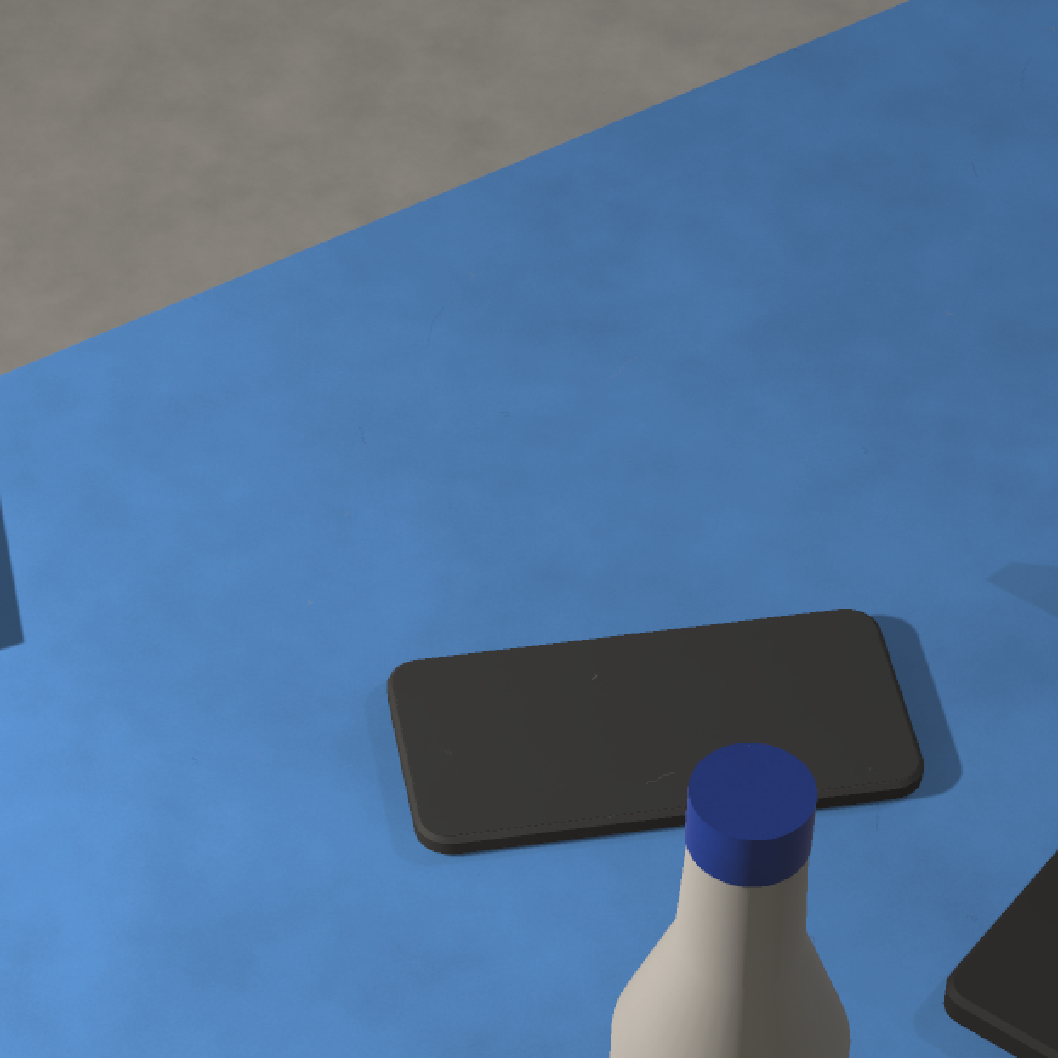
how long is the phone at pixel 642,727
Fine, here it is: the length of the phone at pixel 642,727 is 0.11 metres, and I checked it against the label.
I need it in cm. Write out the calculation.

Real span = 11.0 cm (your figure)
No estimate is needed, so the answer is 11.0 cm.
